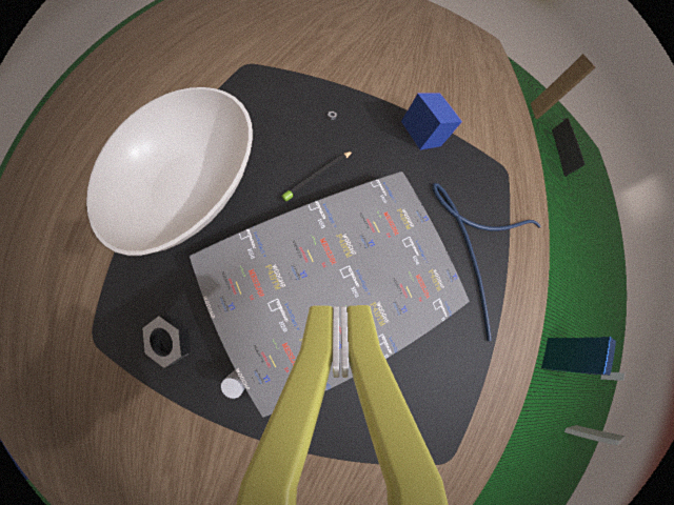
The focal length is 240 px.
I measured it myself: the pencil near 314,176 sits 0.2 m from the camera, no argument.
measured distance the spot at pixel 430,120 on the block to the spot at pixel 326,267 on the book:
0.18 m.
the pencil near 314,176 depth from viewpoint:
0.2 m.
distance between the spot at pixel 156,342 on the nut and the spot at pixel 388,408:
0.18 m.
